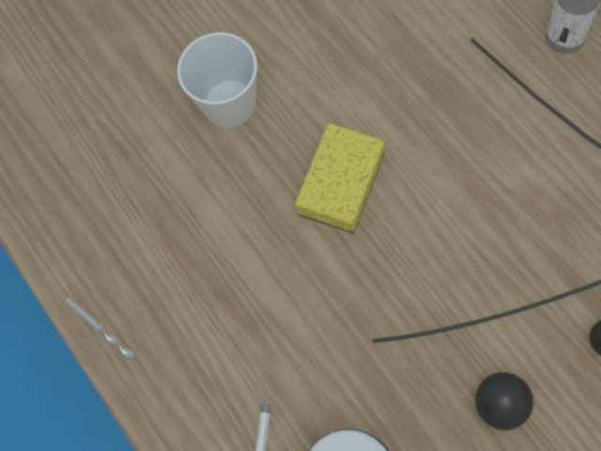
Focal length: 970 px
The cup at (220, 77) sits 111.6 centimetres from the camera.
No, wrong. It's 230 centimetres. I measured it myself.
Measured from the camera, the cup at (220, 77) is 230 centimetres away.
